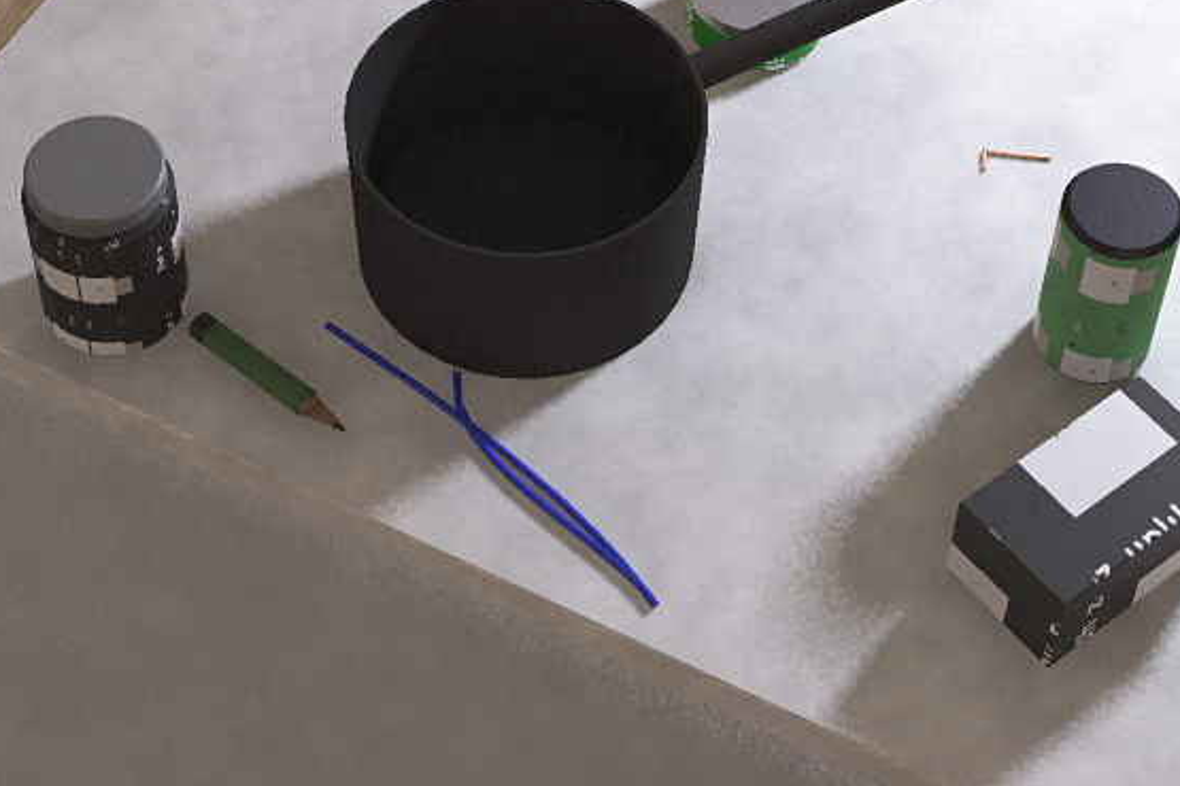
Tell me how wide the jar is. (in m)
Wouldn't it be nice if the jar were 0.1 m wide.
0.08 m

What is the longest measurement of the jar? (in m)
0.14 m

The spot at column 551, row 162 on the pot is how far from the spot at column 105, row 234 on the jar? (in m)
0.29 m

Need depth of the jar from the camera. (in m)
1.55 m

